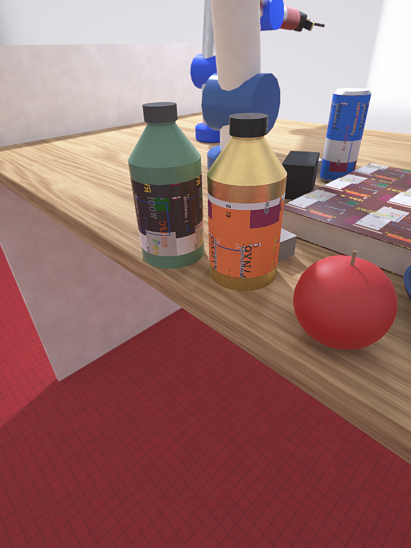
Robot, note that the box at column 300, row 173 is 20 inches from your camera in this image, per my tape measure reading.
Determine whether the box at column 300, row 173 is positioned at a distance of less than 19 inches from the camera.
no
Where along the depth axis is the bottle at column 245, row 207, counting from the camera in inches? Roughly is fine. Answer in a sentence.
Along the camera's viewing axis, the bottle at column 245, row 207 is 11 inches out.
